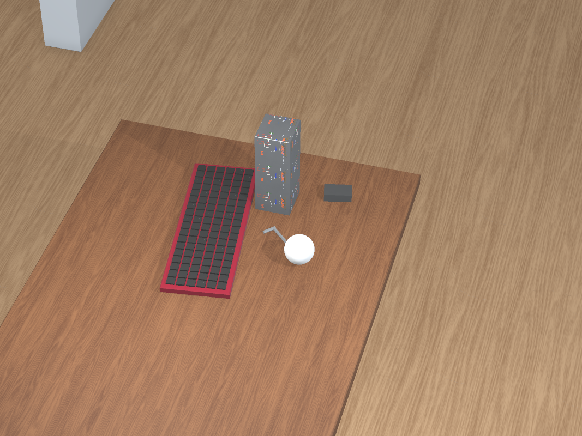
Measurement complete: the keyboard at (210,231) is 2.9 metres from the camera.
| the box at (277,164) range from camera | 2.88 metres. |
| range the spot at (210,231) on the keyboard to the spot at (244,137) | 1.22 metres. |
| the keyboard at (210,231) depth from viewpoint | 2.9 metres. |
